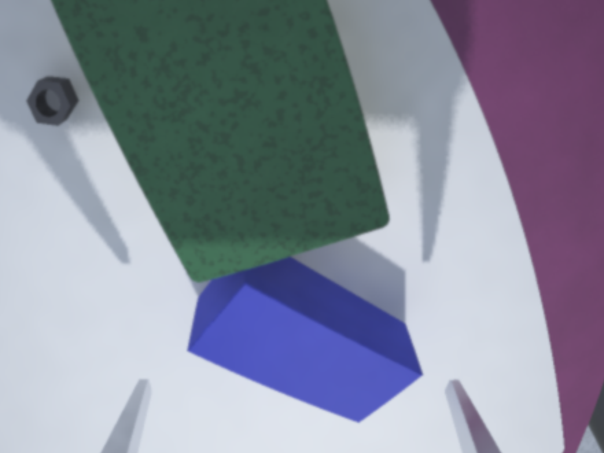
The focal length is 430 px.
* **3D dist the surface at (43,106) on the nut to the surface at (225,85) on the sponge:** 6.1 centimetres.
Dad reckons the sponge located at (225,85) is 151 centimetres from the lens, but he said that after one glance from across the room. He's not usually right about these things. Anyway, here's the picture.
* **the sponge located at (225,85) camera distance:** 8.8 centimetres.
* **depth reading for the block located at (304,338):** 12.3 centimetres.
